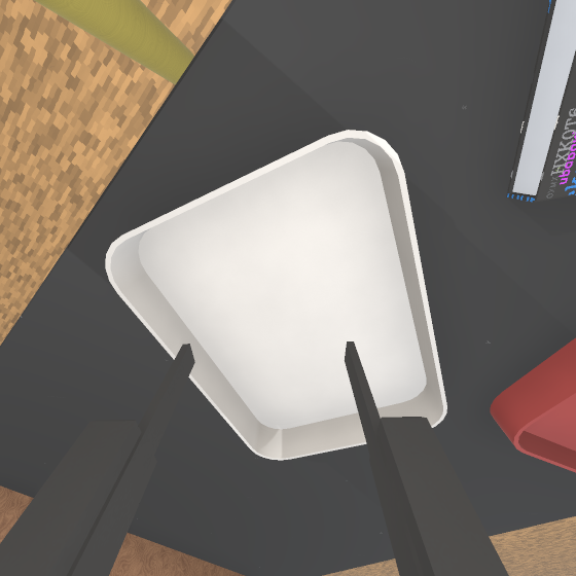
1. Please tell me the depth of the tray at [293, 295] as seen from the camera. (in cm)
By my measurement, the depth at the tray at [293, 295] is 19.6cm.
19.6
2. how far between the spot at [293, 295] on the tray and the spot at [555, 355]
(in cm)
24.4
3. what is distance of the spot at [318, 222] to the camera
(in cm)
16.8
